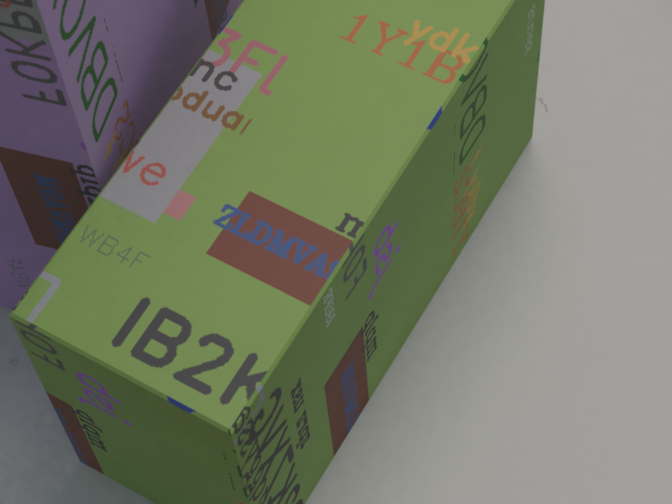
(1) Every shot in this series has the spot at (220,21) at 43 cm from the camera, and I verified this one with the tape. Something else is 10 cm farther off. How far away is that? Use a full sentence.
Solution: It works out to 53 cm.
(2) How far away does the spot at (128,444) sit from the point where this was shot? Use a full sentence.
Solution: Along the camera's viewing axis, the spot at (128,444) is 38 cm out.
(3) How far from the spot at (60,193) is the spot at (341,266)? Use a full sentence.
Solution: As the crow flies, the spot at (341,266) to the spot at (60,193) is 7 cm.
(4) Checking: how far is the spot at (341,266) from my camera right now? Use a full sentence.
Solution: In camera coordinates, the spot at (341,266) has a depth of 35 cm.
